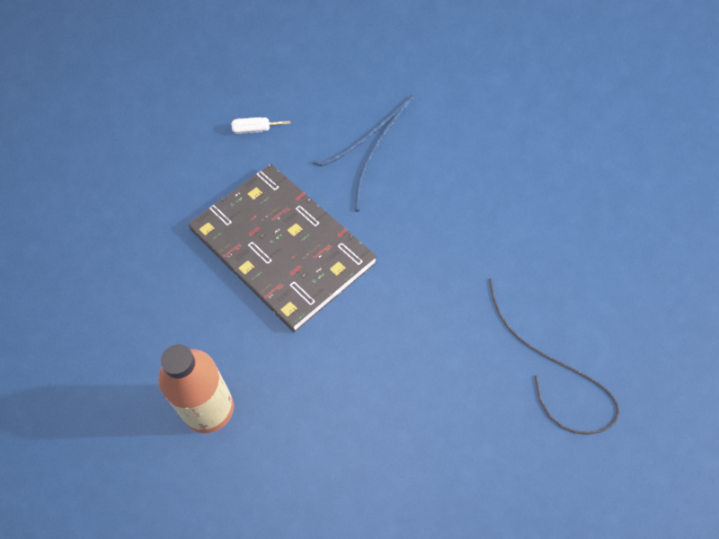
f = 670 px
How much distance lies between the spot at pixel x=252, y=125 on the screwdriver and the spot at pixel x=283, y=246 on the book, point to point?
It's about 20.9 cm.
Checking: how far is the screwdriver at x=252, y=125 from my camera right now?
94.9 cm, roughly.
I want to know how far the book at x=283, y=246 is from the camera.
I'd say 85 cm.
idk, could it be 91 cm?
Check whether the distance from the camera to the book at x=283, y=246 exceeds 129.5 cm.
no
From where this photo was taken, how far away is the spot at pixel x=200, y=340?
About 80.4 cm from the camera.
